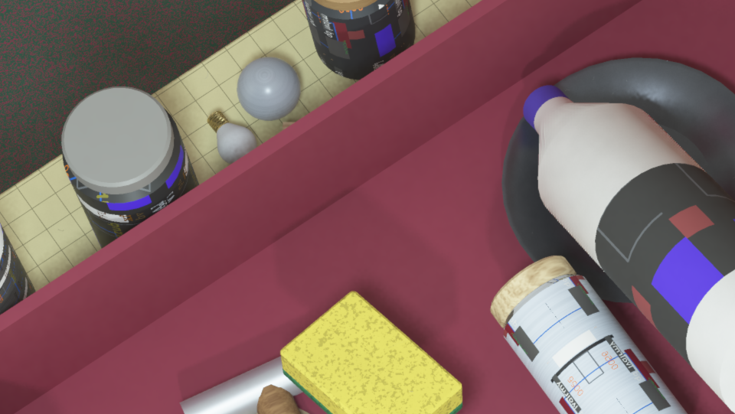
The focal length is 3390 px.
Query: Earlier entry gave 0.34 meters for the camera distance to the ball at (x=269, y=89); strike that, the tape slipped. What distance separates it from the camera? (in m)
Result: The camera sees the ball at (x=269, y=89) at a depth of 2.24 meters.
